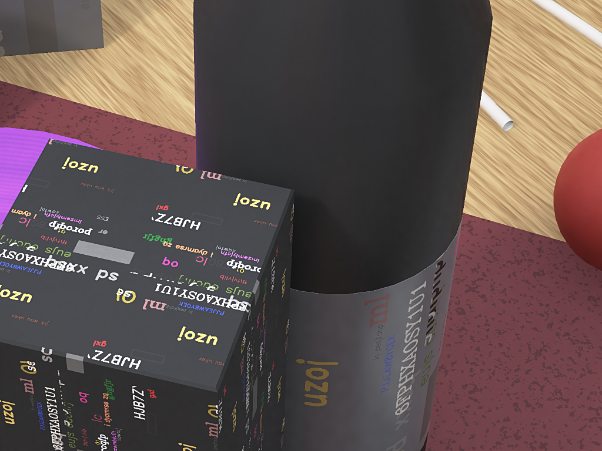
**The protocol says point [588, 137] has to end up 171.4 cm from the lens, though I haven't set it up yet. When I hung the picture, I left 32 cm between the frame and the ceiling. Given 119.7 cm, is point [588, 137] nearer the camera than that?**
yes

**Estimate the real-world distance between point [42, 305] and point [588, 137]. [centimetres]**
34.7

